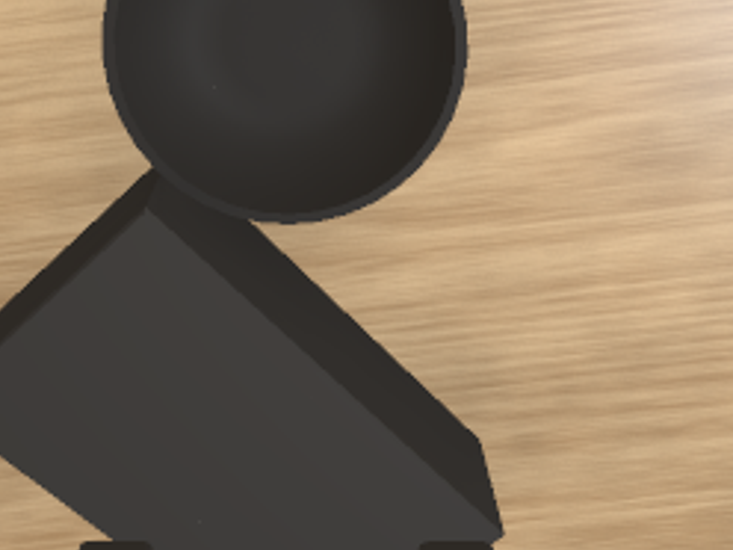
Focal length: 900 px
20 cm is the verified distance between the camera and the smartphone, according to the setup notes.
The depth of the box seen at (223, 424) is 24 cm.
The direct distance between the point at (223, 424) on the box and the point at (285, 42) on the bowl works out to 10 cm.
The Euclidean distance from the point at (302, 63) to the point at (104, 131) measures 6 cm.
